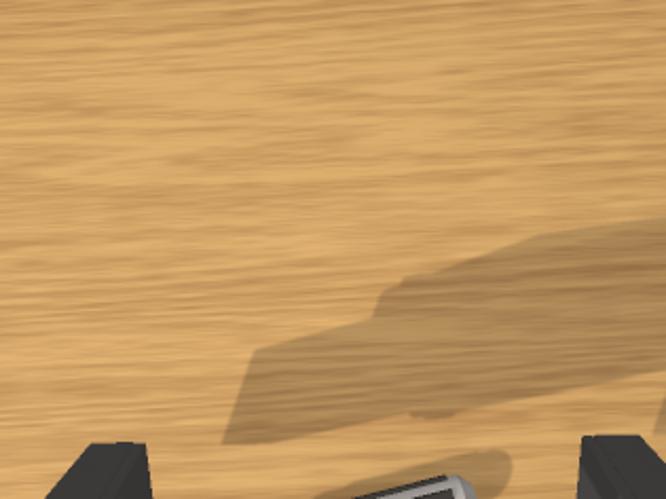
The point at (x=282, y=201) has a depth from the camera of 17.3 centimetres.
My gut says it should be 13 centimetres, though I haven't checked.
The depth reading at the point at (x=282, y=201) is 17.3 centimetres.
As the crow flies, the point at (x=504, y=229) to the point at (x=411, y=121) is 3.5 centimetres.
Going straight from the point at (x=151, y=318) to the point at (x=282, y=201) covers 4.2 centimetres.
